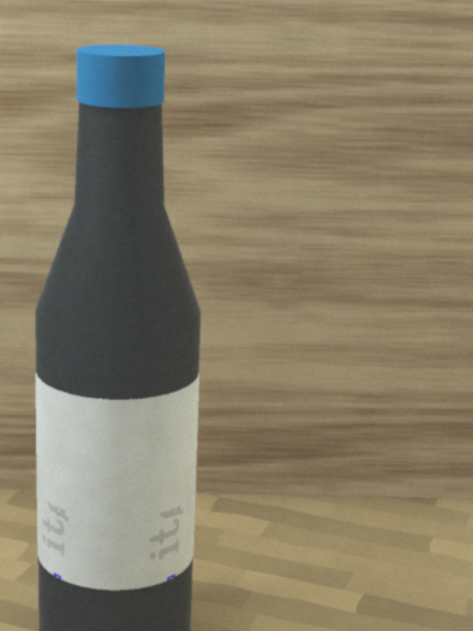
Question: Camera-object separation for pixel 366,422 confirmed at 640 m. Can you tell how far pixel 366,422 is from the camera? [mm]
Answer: It looks closer to 644 millimeters, so I'd double-check that 640 m.

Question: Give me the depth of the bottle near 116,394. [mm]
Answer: 459 millimeters

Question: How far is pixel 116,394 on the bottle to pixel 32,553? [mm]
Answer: 159 millimeters

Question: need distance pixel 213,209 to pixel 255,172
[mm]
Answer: 26 millimeters

